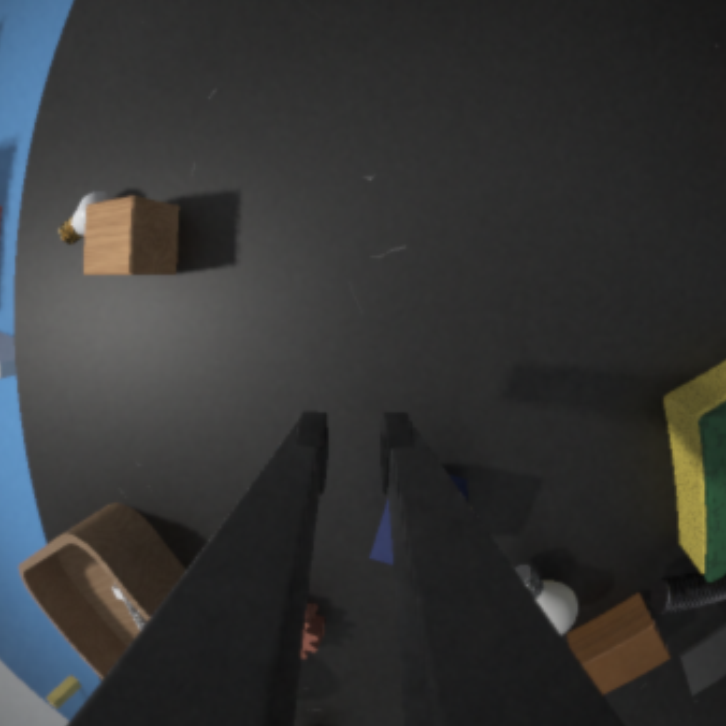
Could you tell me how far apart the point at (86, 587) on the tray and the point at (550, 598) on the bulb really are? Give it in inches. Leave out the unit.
13.7
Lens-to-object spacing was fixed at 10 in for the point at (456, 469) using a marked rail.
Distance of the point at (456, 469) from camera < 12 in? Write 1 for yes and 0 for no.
1
